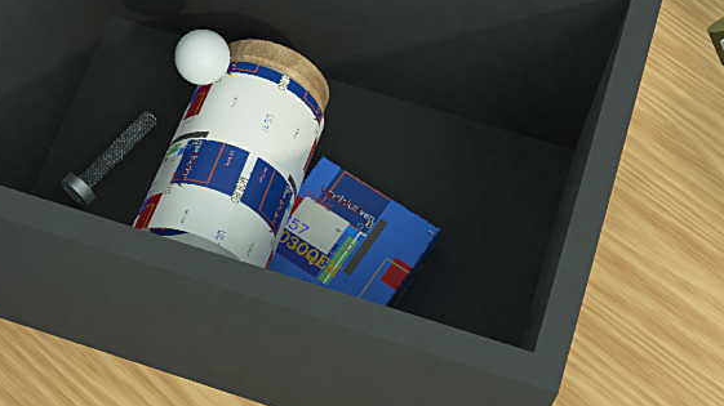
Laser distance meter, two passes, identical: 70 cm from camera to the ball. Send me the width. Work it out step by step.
Depth ~ 70.0 cm (your figure)
Opposite edges: (174, 57), (229, 57)
Size in pixels = 229 - 174 = 55 px
Focal length ~ 1410 px
Actual size = depth * size in pixels / focal length = 70.0 * 55 / 1410 = 2.7 cm
